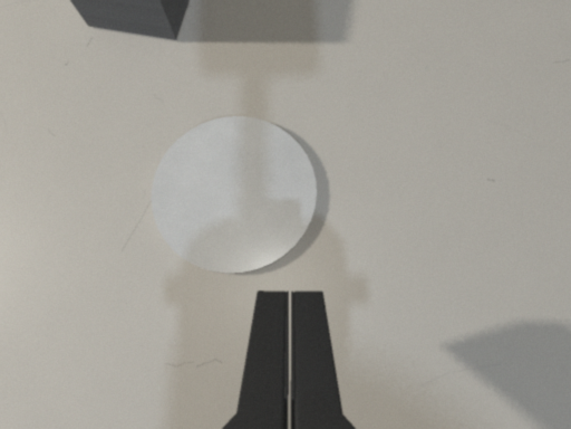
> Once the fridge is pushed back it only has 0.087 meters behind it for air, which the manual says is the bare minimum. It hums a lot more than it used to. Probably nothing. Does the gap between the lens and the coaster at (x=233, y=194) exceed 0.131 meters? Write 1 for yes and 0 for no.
1
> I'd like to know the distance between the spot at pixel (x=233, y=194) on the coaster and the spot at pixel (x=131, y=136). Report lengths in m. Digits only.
0.07
